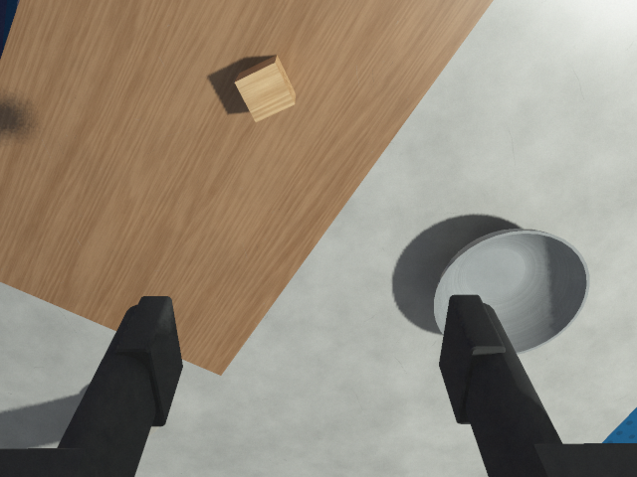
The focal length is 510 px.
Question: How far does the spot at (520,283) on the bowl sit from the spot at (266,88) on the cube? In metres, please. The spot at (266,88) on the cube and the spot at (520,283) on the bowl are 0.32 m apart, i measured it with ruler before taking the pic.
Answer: 0.32

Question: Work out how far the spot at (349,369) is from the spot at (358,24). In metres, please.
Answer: 0.361

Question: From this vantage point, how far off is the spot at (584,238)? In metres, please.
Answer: 0.498

